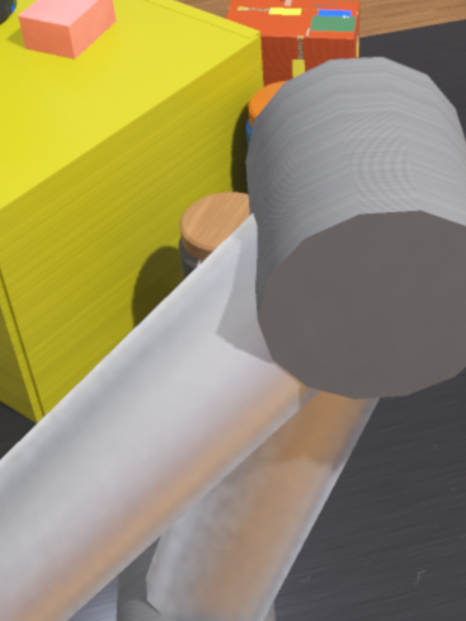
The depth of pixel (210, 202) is 74.2 centimeters.
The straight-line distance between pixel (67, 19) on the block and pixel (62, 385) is 26.2 centimeters.
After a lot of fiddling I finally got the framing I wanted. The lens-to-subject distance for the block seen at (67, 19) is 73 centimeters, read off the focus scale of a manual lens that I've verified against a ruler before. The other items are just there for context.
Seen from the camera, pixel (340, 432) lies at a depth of 33.6 centimeters.
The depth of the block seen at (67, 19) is 73 centimeters.
